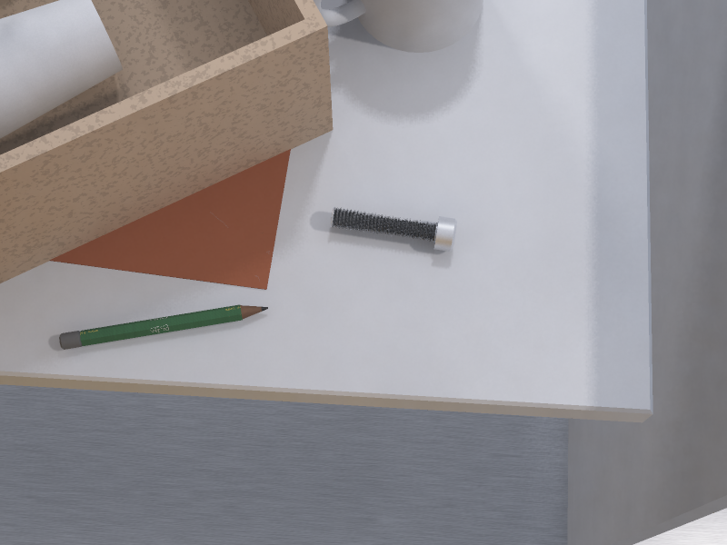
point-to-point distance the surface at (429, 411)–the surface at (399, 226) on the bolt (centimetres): 91.7
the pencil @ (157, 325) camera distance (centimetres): 64.2
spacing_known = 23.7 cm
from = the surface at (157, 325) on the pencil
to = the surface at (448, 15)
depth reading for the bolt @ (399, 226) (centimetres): 65.5
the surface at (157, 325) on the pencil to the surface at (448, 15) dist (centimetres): 23.7
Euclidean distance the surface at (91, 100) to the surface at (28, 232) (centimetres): 10.7
